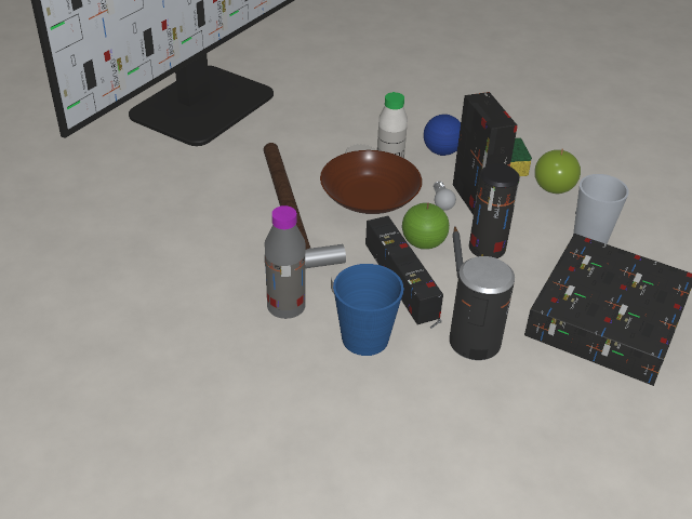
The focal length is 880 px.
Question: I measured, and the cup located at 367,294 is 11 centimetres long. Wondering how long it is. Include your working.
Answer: Actual size ≈ 11.0 cm (your figure)
So the length is 11.0 cm.
